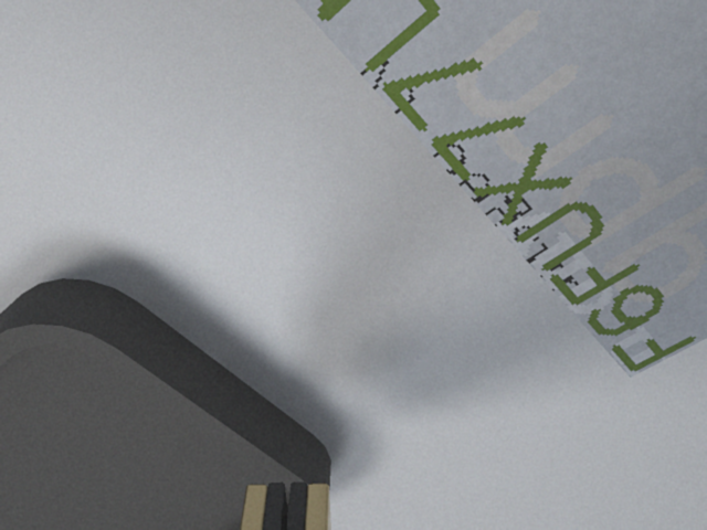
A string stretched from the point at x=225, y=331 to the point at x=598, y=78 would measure 2.6 inches.
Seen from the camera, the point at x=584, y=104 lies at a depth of 2.5 inches.
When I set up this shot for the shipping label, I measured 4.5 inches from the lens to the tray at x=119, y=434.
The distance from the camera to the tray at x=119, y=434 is 4.5 inches.
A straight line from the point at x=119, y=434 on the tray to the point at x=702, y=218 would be 3.8 inches long.
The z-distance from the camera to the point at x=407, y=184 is 3.5 inches.
